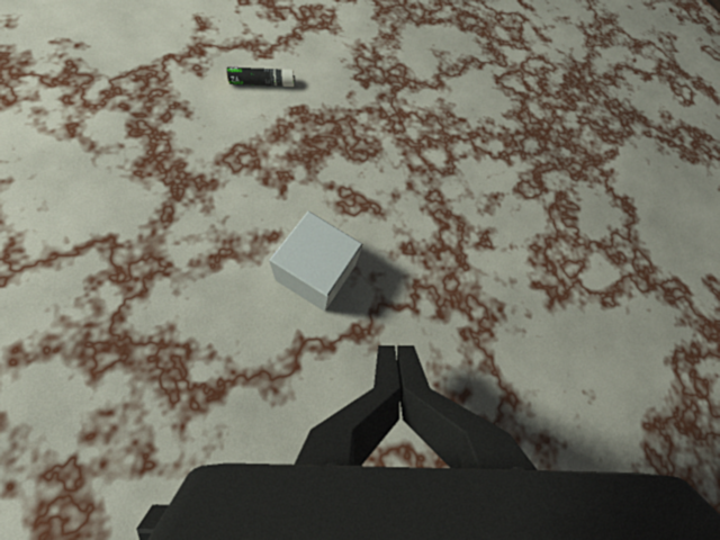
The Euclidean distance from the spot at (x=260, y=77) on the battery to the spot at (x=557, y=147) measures 0.227m.
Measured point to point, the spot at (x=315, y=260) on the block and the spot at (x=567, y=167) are 0.215m apart.
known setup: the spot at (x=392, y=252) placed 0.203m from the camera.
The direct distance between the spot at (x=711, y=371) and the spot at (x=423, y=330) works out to 0.191m.
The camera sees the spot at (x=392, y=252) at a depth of 0.203m.
